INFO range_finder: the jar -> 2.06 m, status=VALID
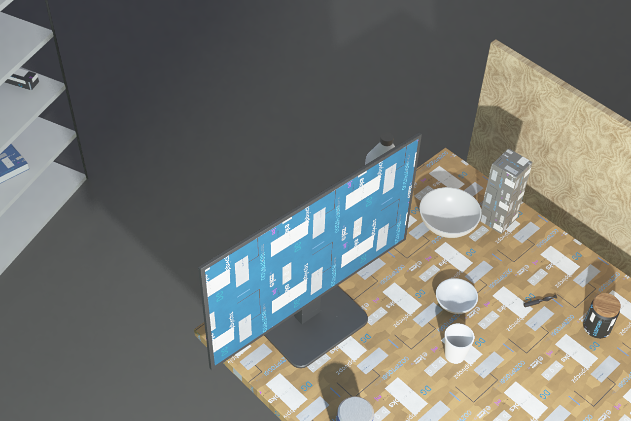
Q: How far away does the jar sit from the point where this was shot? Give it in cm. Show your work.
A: Distance from the camera = 206.0 cm (from the question)
No estimate is needed, so the answer is 206.0 cm.
